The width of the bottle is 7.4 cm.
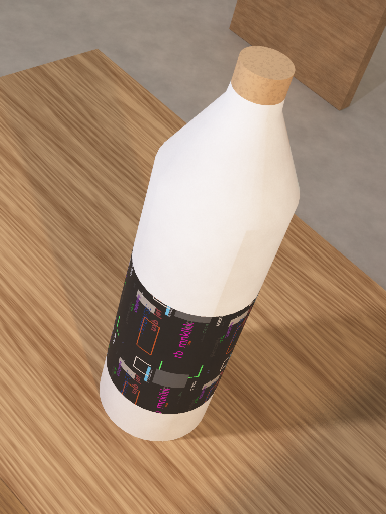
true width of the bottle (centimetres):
7.4
